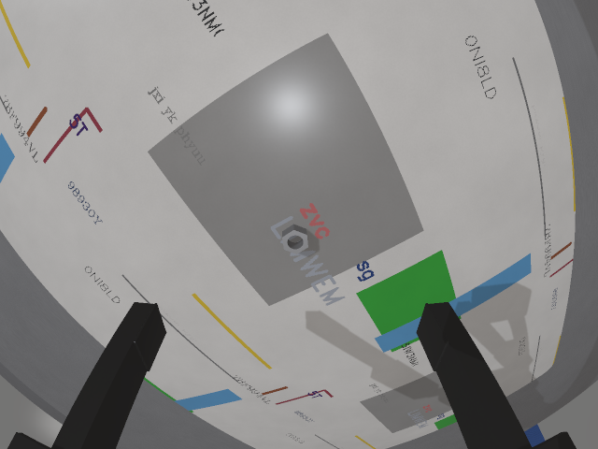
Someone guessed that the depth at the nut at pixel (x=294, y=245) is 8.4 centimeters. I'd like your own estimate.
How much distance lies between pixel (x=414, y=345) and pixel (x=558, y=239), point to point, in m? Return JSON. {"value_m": 0.143}
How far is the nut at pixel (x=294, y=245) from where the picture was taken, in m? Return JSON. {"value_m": 0.158}
